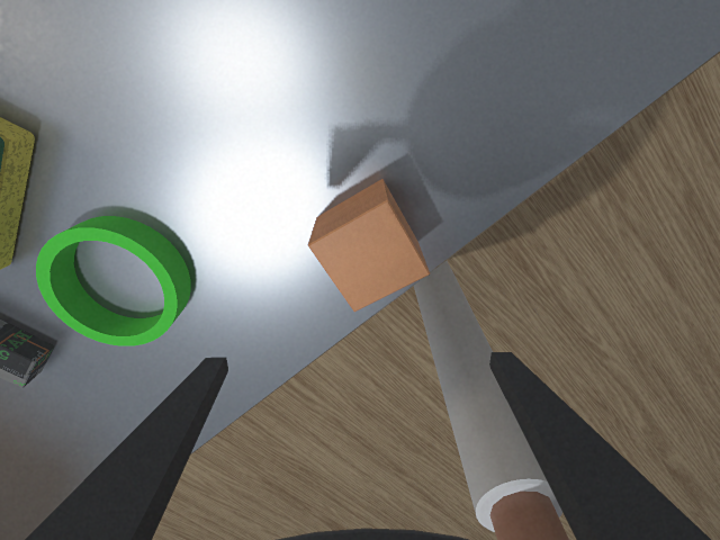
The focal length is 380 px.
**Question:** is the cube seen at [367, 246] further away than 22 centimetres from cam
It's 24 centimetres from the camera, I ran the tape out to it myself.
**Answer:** Yes.

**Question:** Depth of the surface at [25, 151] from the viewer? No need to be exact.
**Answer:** 26 centimetres.

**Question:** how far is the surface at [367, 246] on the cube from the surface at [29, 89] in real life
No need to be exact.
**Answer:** 25 centimetres.

